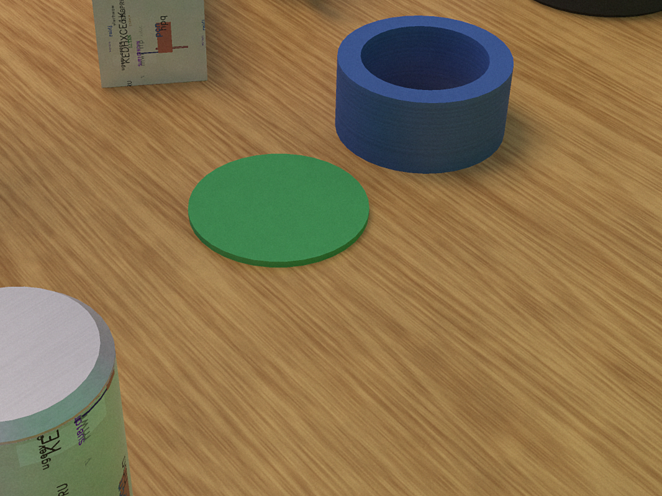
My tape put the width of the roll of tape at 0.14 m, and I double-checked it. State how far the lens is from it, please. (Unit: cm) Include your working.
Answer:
True size ≈ 14.0 cm (as stated)
Edges: (336, 89), (508, 100)
Apparent size = sqrt((508 - 336)^2 + (100 - 89)^2) = 172 px
Focal length ≈ 1190 px
Distance = focal length * true size / apparent size = 1190 * 14.0 / 172 = 96.9 cm
